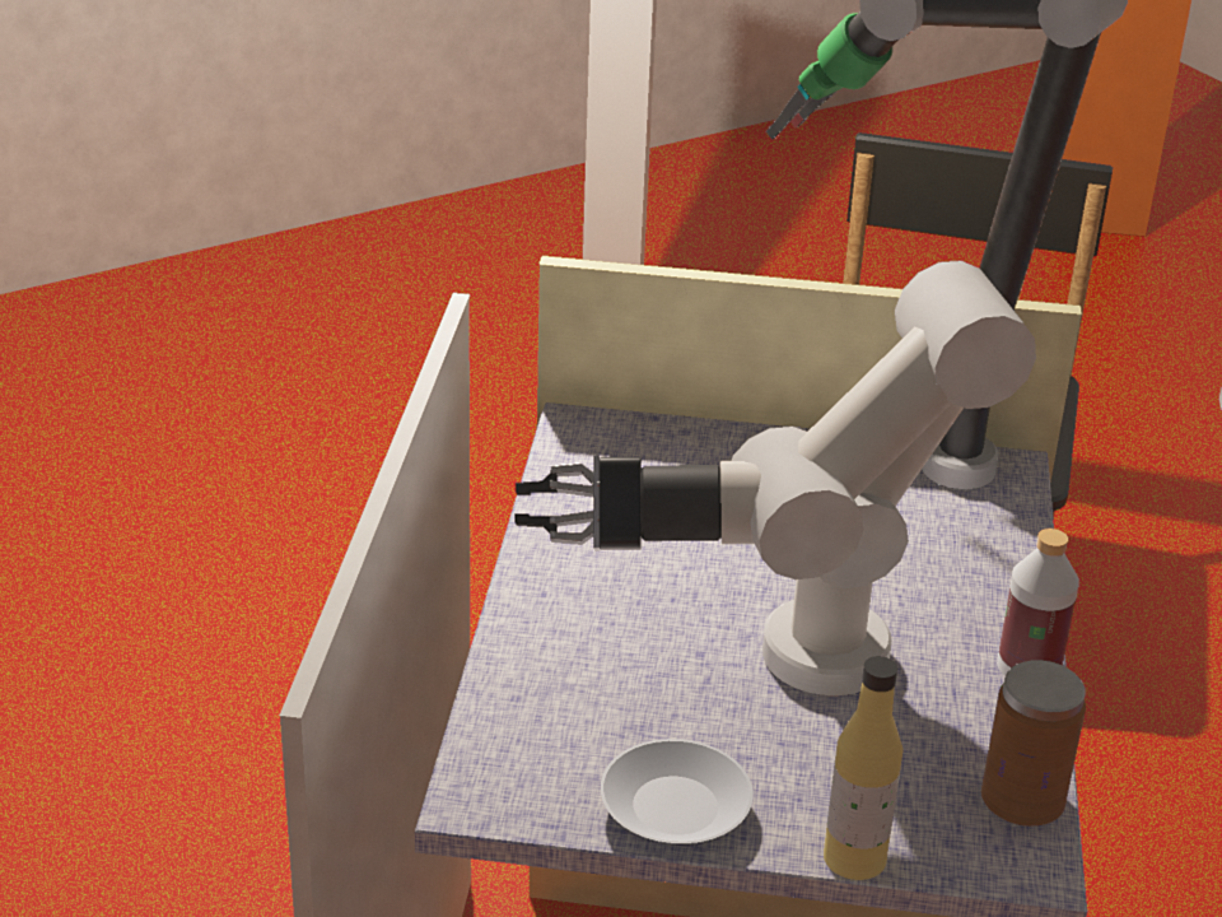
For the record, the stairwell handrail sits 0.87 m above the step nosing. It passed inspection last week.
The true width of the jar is 0.08 m.
